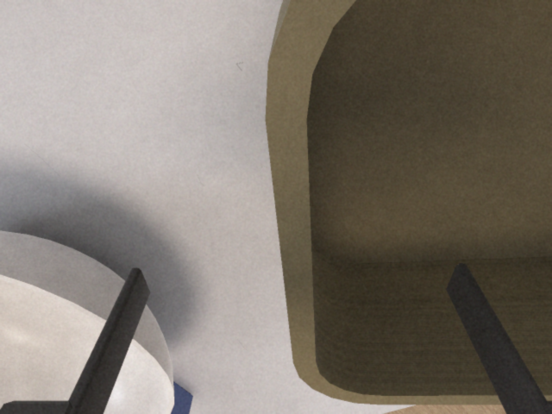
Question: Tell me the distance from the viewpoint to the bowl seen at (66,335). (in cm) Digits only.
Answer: 23.6

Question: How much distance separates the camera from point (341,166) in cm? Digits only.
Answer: 14.9

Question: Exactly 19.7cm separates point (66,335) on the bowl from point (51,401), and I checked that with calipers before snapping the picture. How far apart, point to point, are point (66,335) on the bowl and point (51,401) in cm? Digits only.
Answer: 19.7

